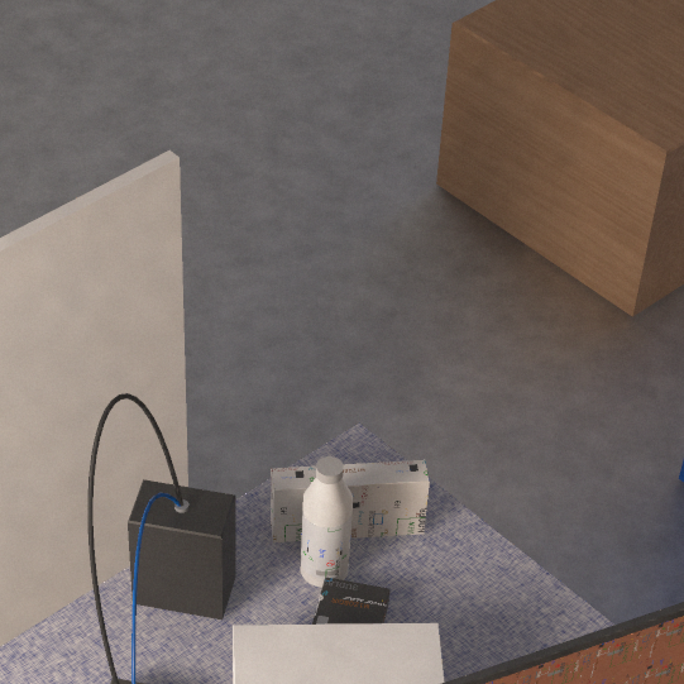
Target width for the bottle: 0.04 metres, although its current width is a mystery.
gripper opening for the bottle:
0.05 metres.
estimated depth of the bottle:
2.15 metres.
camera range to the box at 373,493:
2.22 metres.
